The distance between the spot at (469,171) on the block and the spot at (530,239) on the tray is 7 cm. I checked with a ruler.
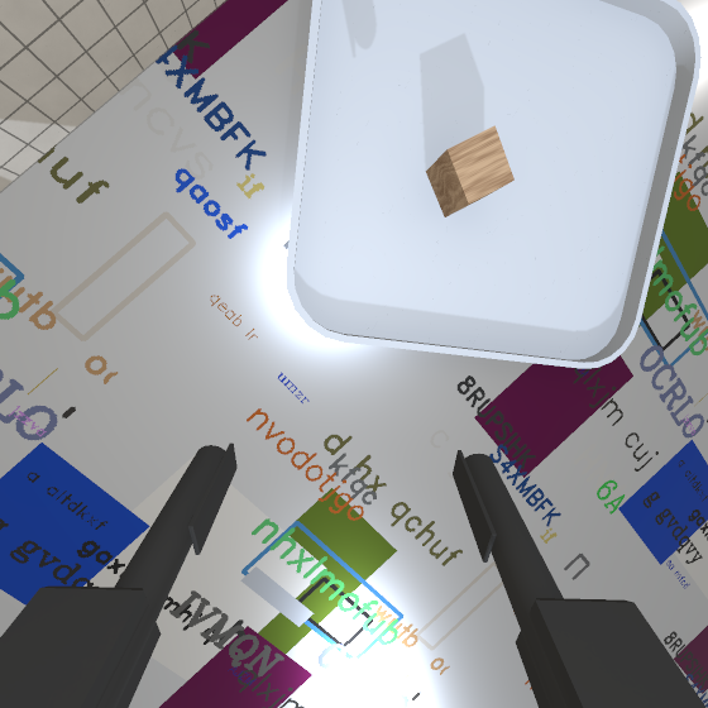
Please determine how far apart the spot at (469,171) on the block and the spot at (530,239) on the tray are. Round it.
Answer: I get 7 cm.
